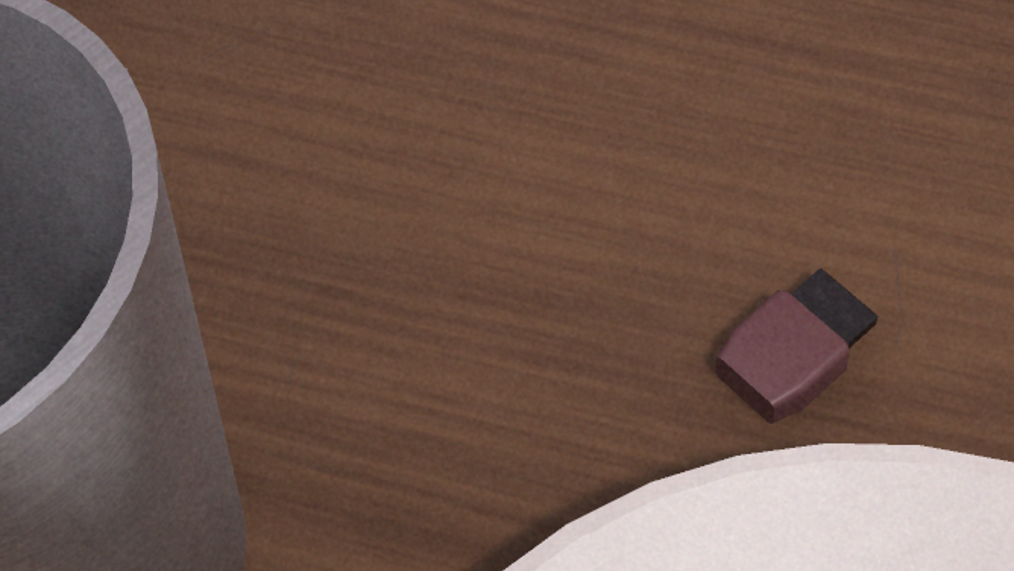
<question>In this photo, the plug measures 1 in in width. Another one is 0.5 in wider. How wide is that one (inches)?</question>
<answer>1.5 in</answer>
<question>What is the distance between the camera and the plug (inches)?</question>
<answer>17 in</answer>
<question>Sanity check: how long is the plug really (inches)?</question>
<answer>1.5 in</answer>
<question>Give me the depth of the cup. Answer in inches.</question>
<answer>12 in</answer>
